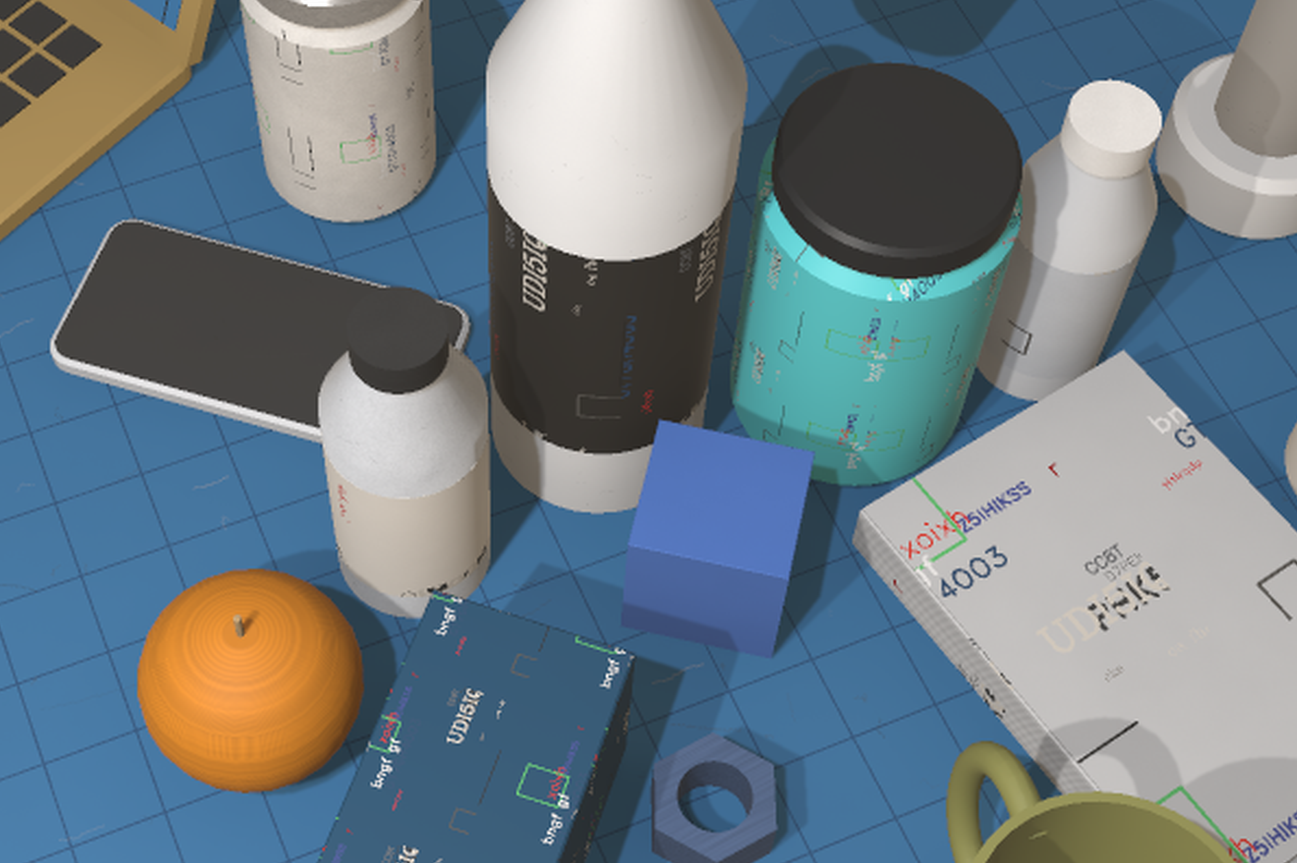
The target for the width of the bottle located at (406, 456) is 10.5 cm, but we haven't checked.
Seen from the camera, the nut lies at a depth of 72.7 cm.
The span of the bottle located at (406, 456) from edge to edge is 5 cm.
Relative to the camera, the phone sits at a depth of 81.4 cm.
